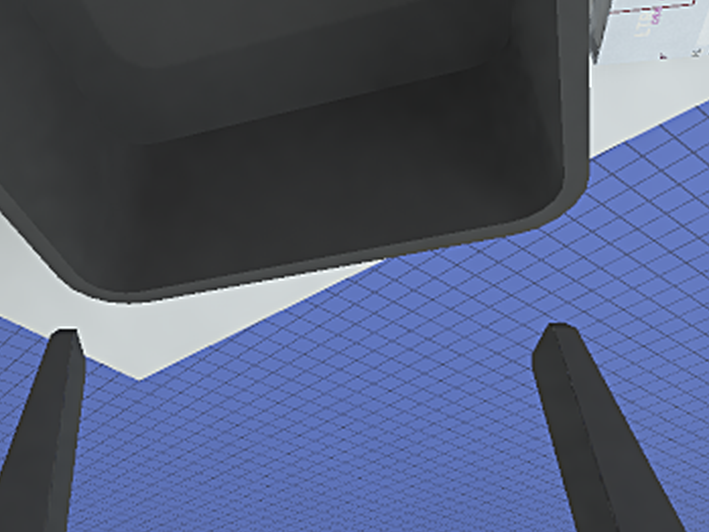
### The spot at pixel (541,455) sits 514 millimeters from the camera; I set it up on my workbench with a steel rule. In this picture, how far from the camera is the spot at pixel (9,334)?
about 365 millimeters

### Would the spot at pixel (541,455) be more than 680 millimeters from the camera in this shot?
nope

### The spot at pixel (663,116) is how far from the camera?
about 283 millimeters

